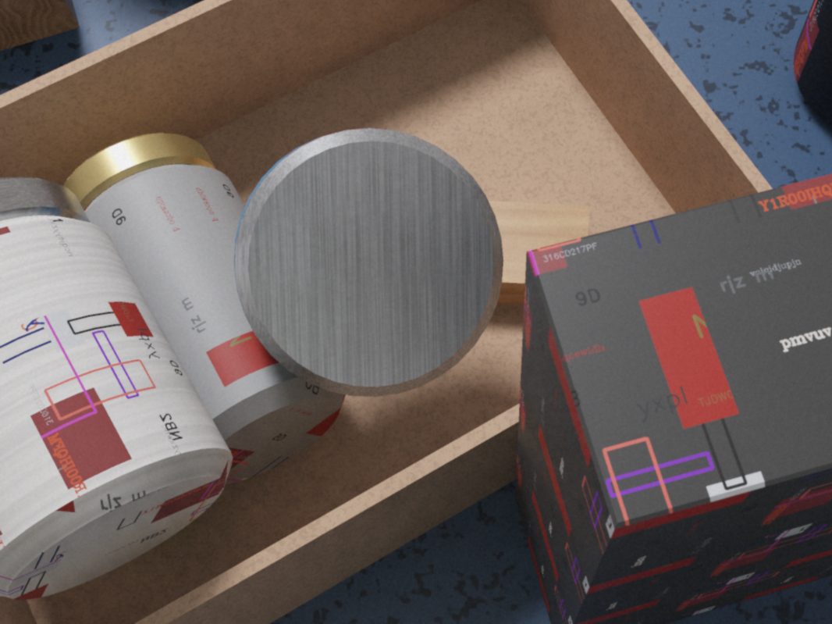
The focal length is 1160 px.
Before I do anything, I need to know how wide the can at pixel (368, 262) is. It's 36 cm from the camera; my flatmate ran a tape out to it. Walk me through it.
Depth ~ 36.0 cm (from the question)
Endpoints: (234, 262), (503, 262)
Apparent size = 503 - 234 = 269 px
True size = depth * apparent size / focal length = 36.0 * 269 / 1160 = 8.3 cm
